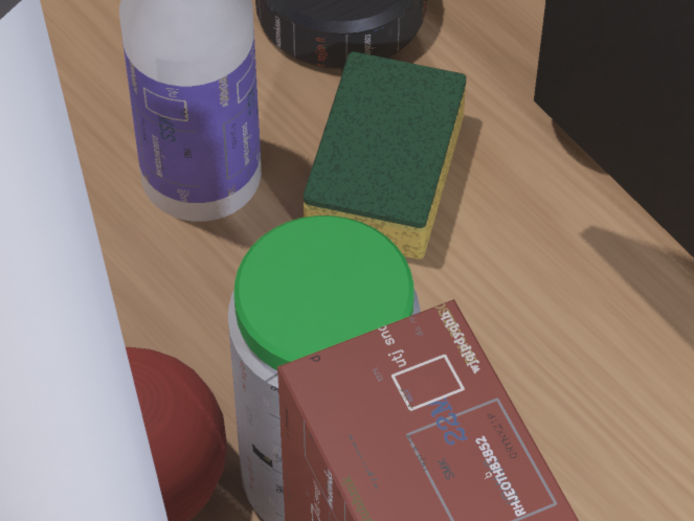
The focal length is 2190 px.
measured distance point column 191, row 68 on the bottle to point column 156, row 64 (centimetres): 1.5
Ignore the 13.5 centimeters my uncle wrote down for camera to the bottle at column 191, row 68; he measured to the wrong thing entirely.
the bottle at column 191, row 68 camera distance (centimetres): 92.6
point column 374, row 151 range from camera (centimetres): 100.4
